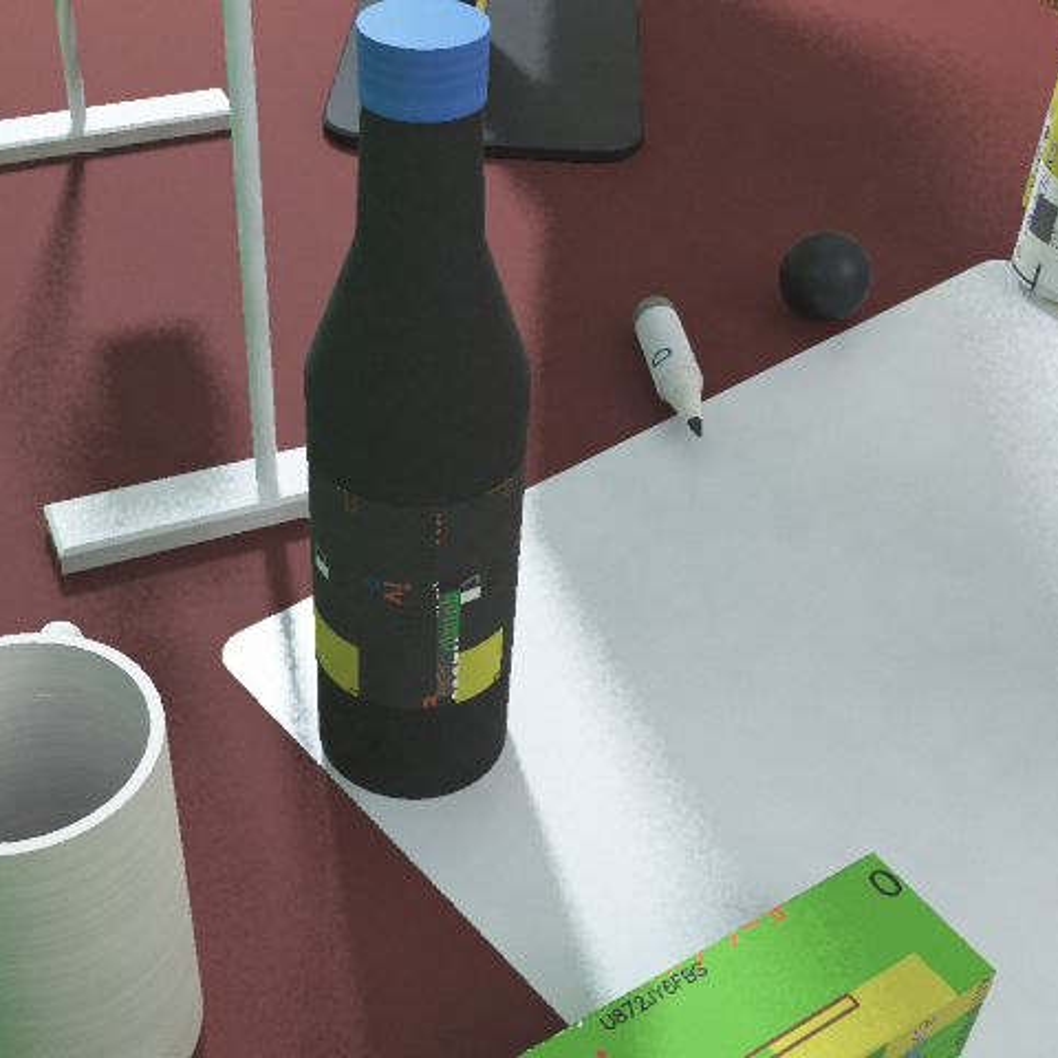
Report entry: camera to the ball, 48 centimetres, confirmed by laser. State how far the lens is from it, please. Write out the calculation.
Depth = 48.0 cm (given)
So the depth is 48.0 cm.
